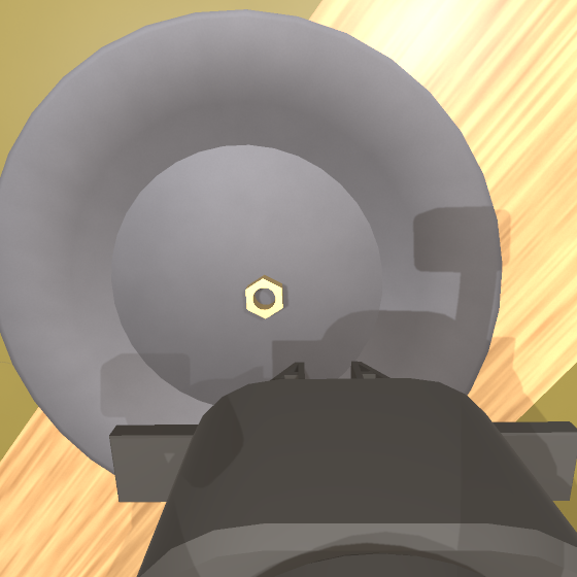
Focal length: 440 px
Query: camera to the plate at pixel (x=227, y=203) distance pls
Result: 23.3 centimetres
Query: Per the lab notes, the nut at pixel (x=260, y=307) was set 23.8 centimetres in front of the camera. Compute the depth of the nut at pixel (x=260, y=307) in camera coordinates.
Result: 23.8 centimetres
